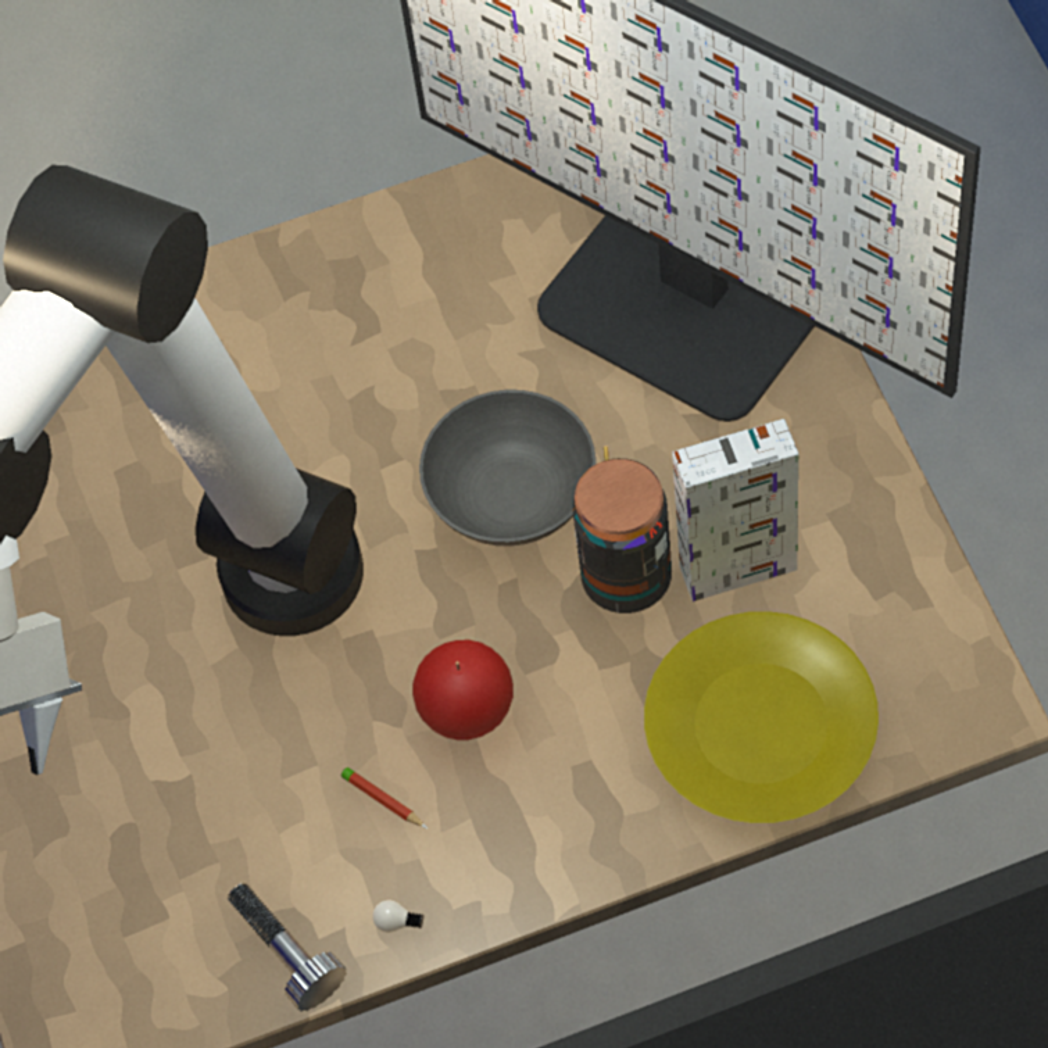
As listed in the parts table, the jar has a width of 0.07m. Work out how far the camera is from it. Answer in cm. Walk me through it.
Physical size = 7.0 cm (as stated)
Edges: (576, 540), (667, 531)
Apparent size = √((667 - 576)² + (540 - 531)²) = 91 px
Focal length ≈ 2900 px
Depth = focal length · physical size / apparent size = 2900 · 7.0 / 91 = 223.1 cm
